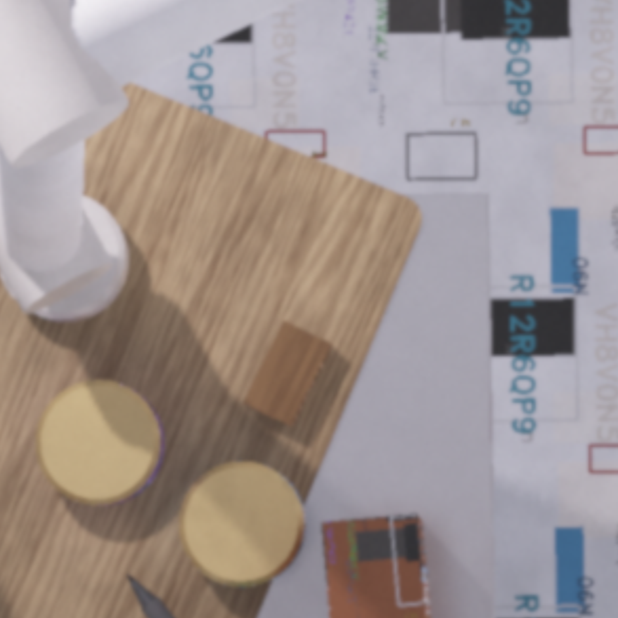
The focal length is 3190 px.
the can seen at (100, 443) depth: 2.16m
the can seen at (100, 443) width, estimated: 0.09m
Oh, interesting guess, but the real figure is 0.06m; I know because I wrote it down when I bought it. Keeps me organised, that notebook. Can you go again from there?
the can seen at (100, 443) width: 0.06m
